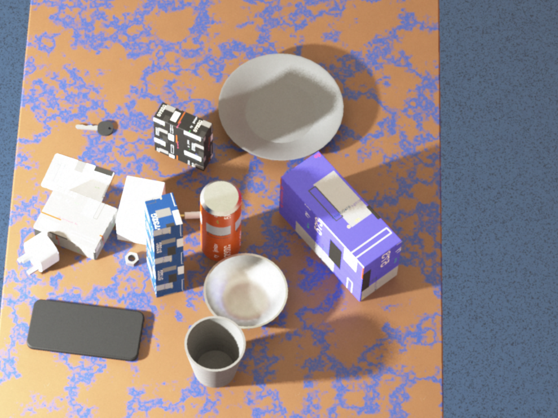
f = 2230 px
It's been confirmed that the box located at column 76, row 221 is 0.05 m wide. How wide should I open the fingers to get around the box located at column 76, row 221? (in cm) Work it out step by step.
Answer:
Actual size = 5.0 cm (your figure)
So the width is 5.0 cm.
